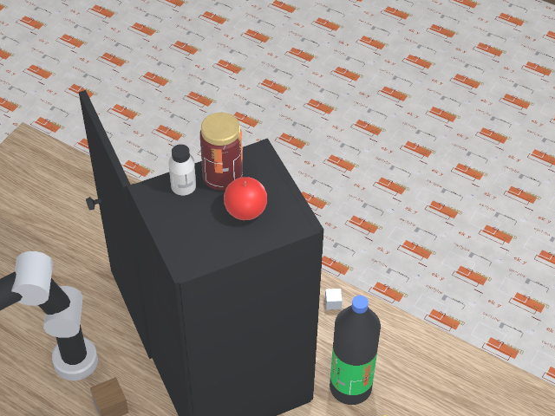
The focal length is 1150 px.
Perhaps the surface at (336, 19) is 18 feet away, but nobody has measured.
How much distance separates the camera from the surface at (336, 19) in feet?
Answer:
Around 14.3 feet.
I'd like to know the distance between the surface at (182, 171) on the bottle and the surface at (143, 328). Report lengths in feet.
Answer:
Around 1.8 feet.
